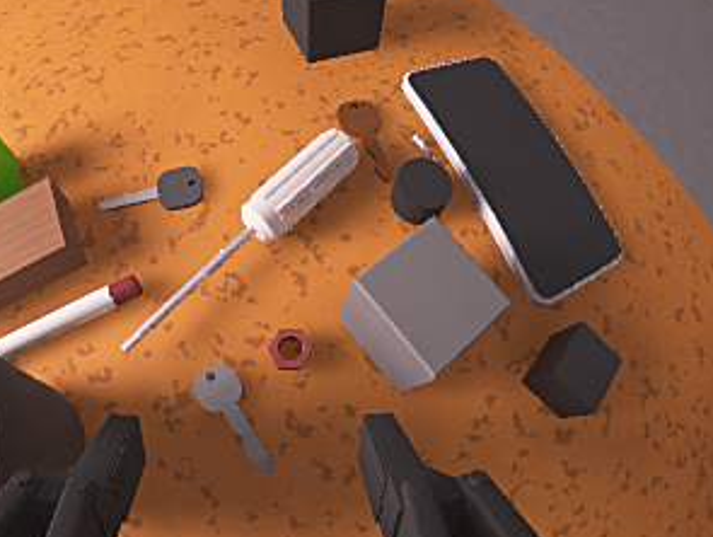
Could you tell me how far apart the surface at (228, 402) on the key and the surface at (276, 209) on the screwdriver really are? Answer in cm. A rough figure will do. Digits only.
8
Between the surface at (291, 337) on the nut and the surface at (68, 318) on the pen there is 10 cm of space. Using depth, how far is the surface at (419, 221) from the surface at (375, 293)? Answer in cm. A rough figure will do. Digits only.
8
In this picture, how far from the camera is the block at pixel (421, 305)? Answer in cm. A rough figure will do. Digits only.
14
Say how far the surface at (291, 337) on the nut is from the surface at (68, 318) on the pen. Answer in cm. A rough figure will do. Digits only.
10
